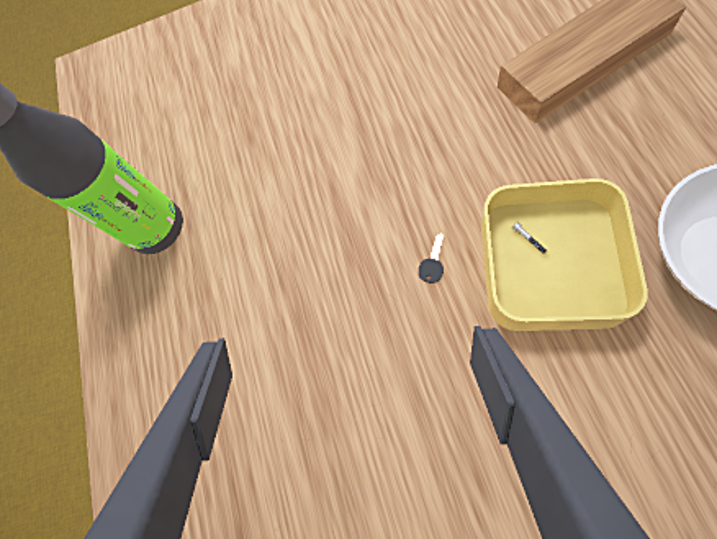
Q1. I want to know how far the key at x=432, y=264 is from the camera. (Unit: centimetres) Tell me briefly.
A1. Roughly 38.5 cm from the viewpoint.

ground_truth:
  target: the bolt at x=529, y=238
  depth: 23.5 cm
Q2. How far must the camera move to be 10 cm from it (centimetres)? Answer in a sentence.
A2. It works out to 13.5 cm.

